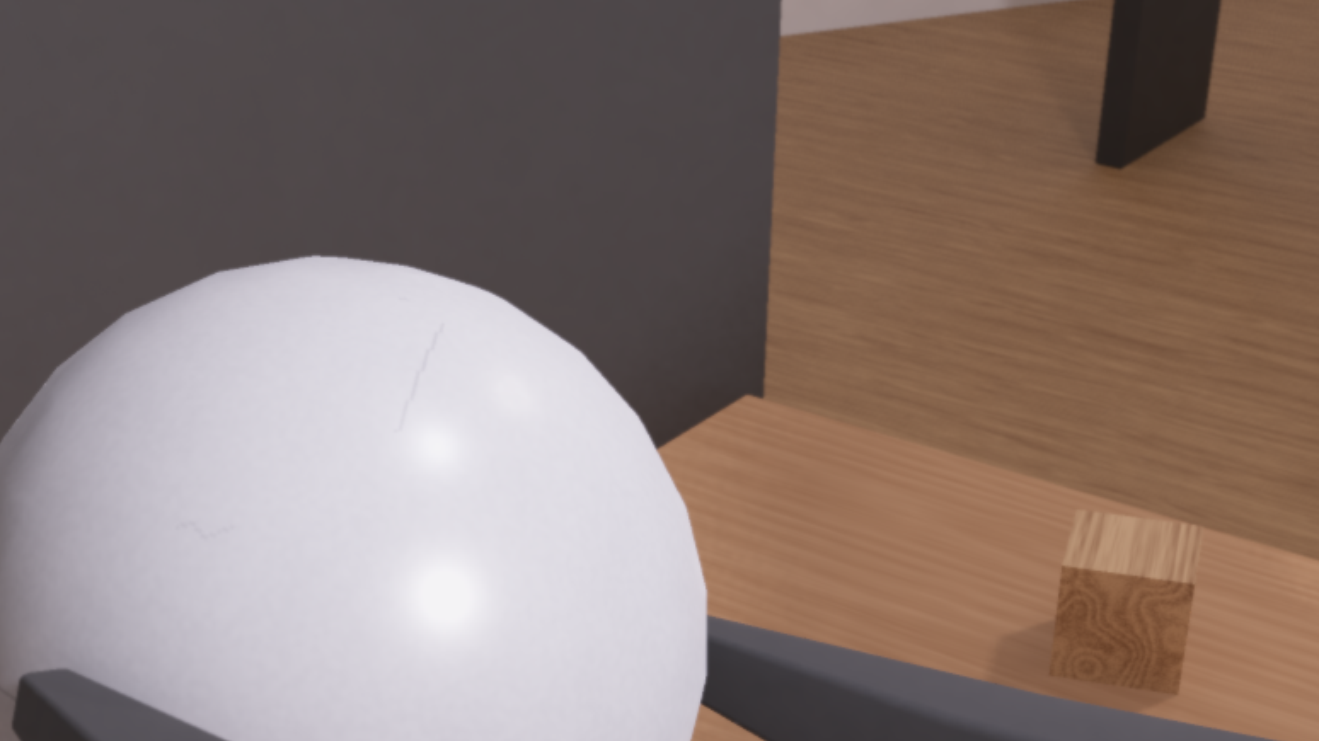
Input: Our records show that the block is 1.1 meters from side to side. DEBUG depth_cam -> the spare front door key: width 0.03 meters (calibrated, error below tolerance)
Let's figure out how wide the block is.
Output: 1.1 meters can't be right. It looks like about 0.04 meters.
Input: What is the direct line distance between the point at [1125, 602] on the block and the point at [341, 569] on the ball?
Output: 0.53 meters.
